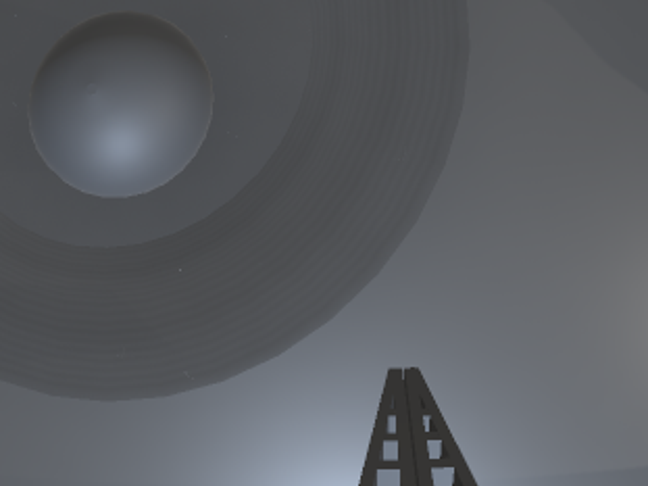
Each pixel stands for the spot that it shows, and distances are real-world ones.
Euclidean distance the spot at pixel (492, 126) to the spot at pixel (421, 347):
88 millimetres.
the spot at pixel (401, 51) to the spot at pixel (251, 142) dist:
60 millimetres.
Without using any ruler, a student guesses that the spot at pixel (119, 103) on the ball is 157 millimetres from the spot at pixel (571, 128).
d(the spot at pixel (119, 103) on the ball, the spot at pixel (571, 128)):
164 millimetres.
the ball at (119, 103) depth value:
143 millimetres.
